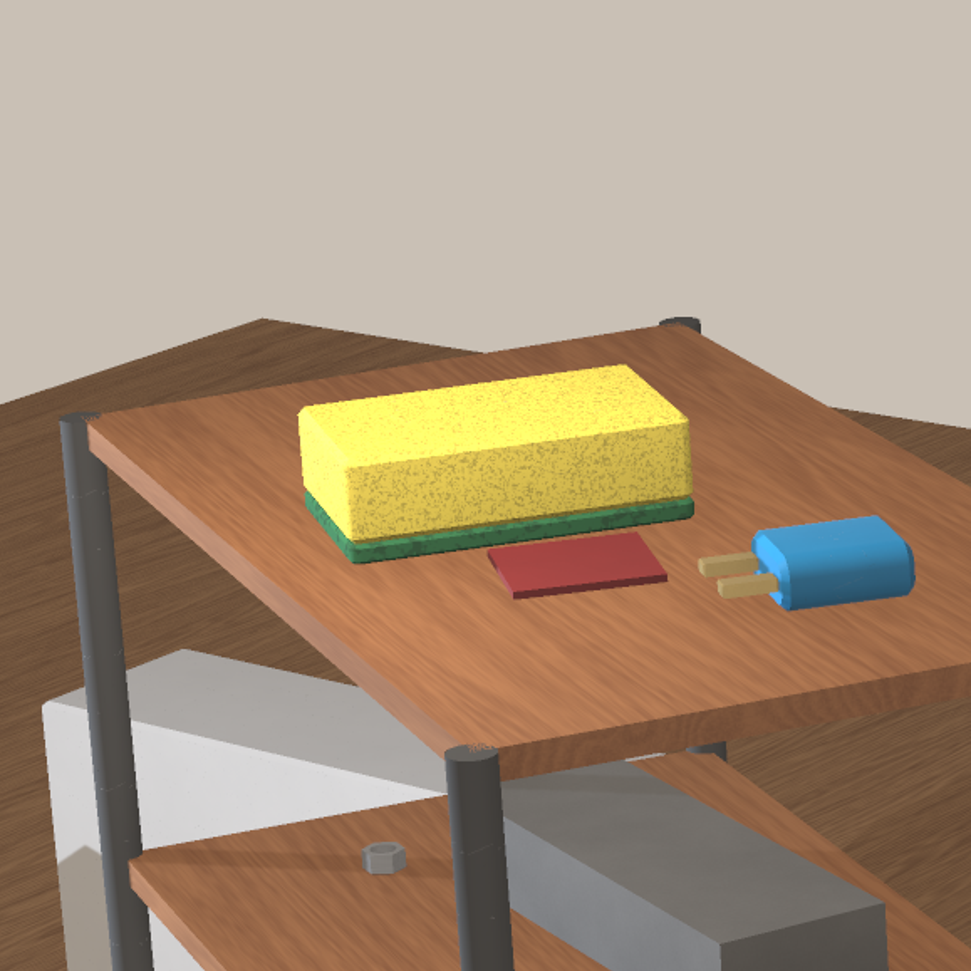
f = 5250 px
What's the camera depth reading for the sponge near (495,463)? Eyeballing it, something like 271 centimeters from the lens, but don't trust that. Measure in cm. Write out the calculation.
Actual span ≈ 11.8 cm
Edges: (307, 488), (687, 438)
Span in pixels = sqrt((687 - 307)^2 + (488 - 438)^2) = 383 px
Depth = focal length * actual span / span in pixels = 5250 * 11.8 / 383 = 161.7 cm
